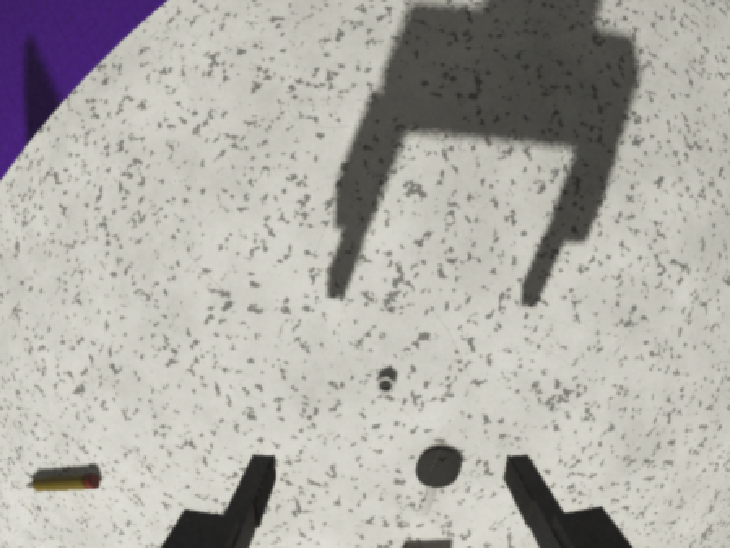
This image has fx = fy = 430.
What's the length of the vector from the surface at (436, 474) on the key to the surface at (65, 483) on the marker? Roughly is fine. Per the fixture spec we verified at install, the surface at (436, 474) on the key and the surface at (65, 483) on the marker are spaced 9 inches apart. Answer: 9 inches
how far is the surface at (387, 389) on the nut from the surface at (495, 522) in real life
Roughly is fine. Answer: Around 4 inches
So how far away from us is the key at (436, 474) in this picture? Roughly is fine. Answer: Around 8 inches
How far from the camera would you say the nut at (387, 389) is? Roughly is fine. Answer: Around 8 inches
